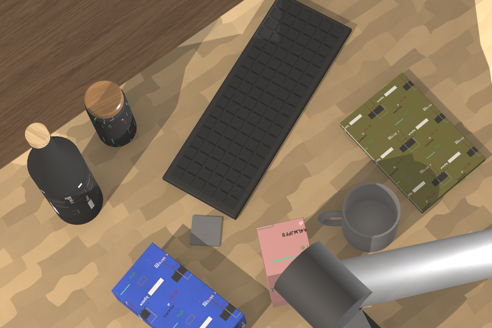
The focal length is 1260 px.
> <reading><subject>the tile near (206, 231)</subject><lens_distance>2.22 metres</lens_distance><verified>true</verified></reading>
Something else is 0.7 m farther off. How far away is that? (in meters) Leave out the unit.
2.92
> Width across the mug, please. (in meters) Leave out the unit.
0.11
